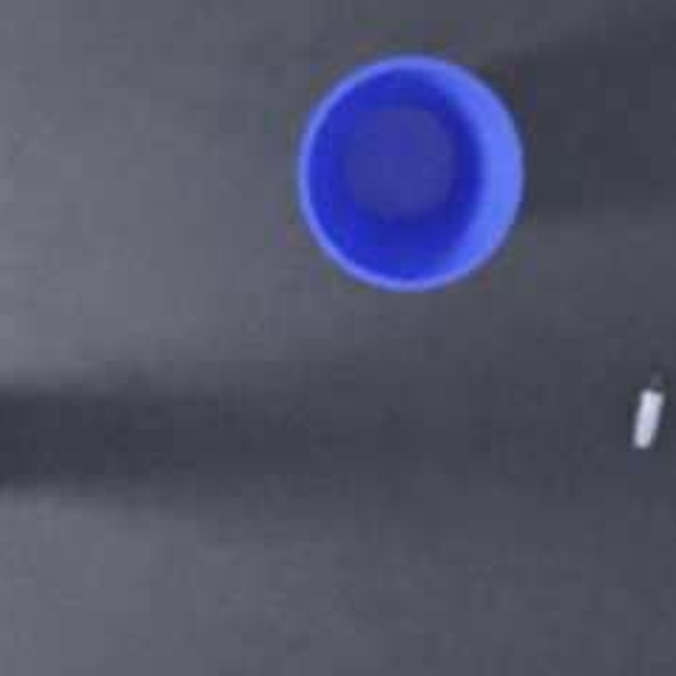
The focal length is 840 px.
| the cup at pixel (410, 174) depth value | 38 cm |
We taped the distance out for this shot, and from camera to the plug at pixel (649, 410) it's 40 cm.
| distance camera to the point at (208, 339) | 41 cm |
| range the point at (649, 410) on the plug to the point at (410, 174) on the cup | 16 cm |
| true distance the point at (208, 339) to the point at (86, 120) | 11 cm |
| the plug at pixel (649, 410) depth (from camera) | 40 cm |
